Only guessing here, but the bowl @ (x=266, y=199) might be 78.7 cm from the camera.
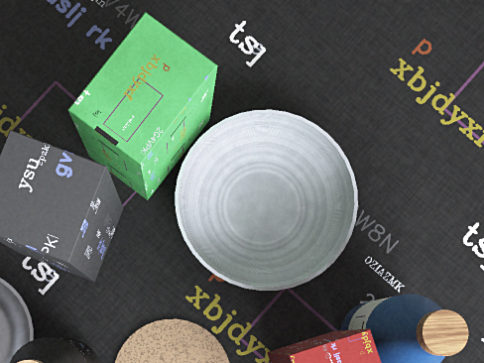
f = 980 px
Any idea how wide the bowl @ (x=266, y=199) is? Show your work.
Distance from the camera ≈ 83.2 cm
Edges: (176, 200), (357, 200)
Size in the image = 357 − 176 = 181 px
Actual size = distance from the camera × size in the image / focal length = 83.2 × 181 / 980 = 15.4 cm
